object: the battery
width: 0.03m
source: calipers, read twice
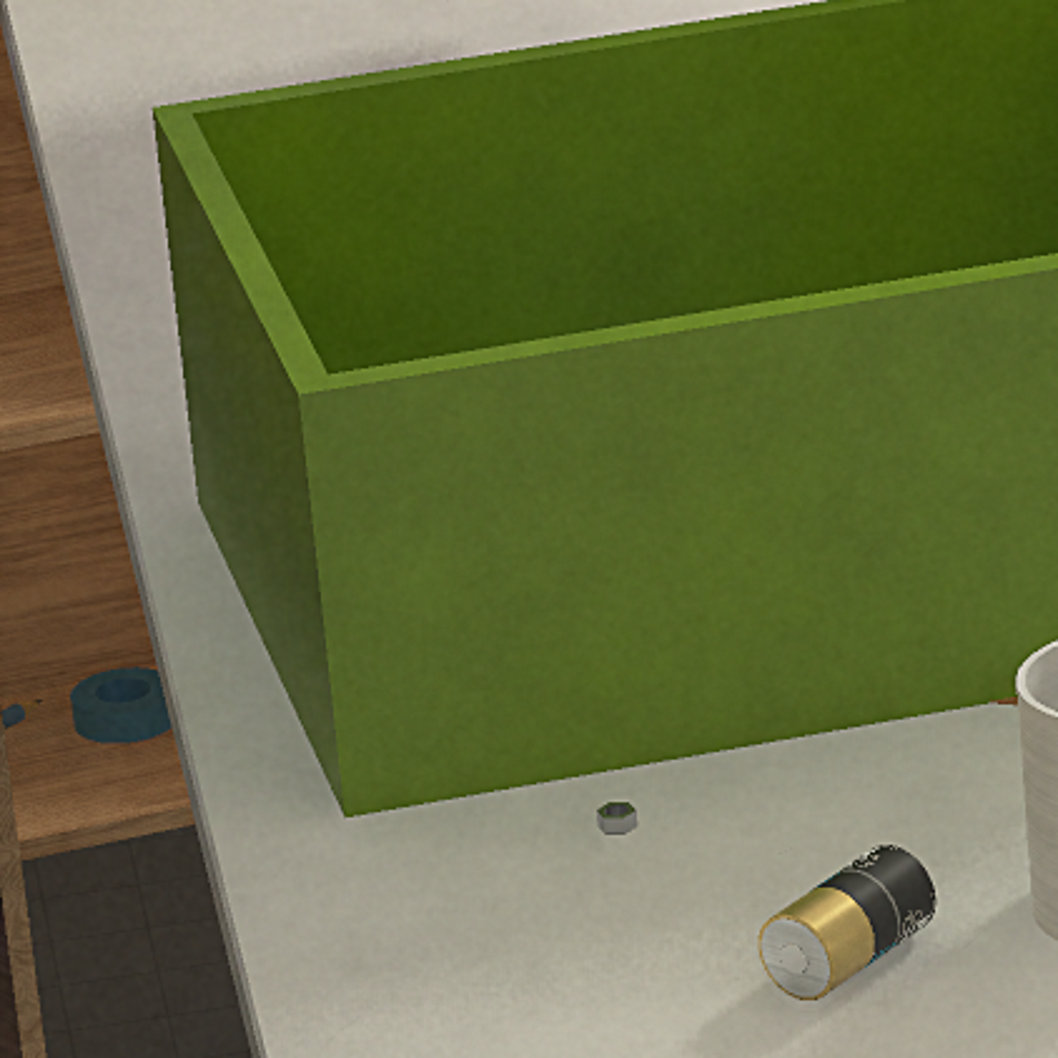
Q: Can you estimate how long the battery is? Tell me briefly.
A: 0.06m.
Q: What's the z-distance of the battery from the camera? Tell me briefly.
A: The camera is 2.55m from the battery.
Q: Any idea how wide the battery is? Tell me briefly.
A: 0.03m wide.
